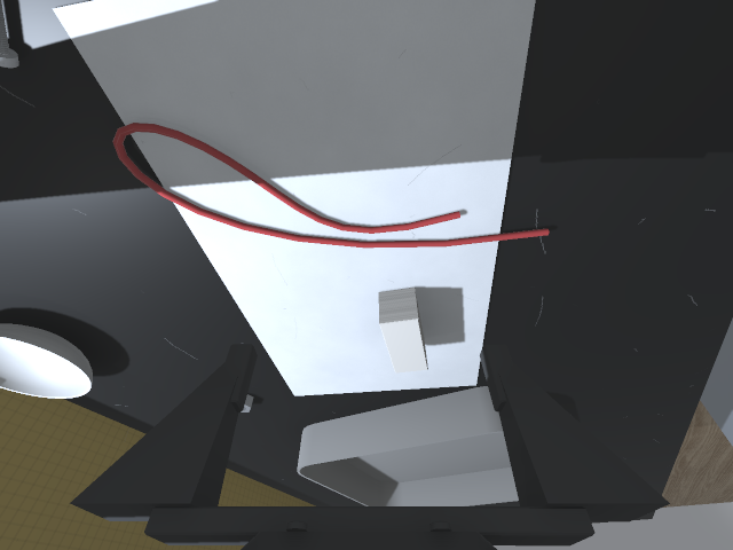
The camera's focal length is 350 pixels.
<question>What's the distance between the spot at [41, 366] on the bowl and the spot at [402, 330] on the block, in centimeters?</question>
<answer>39.6cm</answer>
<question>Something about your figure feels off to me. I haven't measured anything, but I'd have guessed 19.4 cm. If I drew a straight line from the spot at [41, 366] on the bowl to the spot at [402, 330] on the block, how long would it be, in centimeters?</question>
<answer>39.6cm</answer>
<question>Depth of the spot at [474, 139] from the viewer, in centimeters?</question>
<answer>20cm</answer>
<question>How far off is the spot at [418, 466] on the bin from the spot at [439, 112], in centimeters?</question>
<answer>59.8cm</answer>
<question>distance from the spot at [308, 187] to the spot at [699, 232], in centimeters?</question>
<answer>27.7cm</answer>
